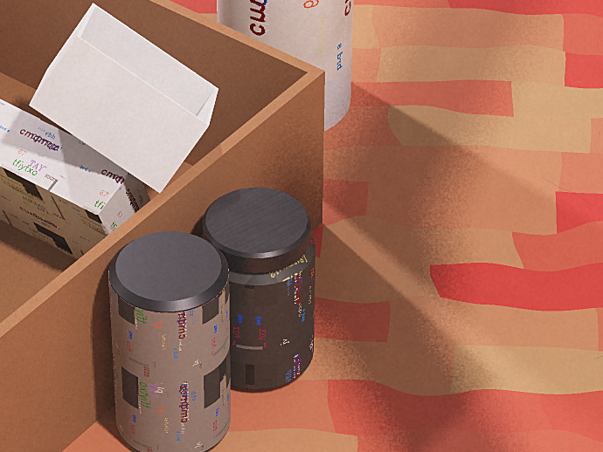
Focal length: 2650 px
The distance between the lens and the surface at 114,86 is 152 cm.
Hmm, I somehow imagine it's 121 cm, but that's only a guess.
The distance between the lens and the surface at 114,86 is 152 cm.
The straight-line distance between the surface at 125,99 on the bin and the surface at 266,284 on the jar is 14 cm.
